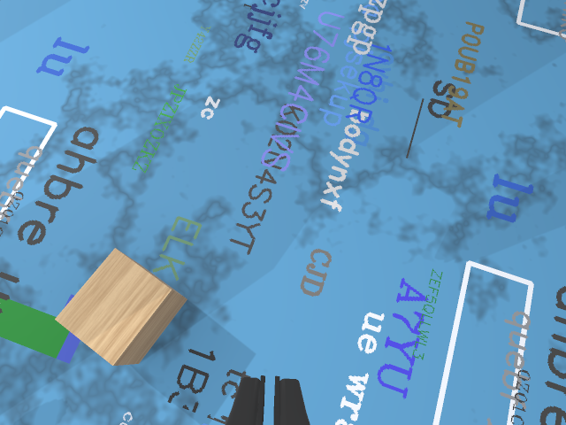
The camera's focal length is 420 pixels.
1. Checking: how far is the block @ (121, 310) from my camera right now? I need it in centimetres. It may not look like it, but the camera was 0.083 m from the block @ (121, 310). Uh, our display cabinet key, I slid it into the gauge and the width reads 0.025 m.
8.3 cm
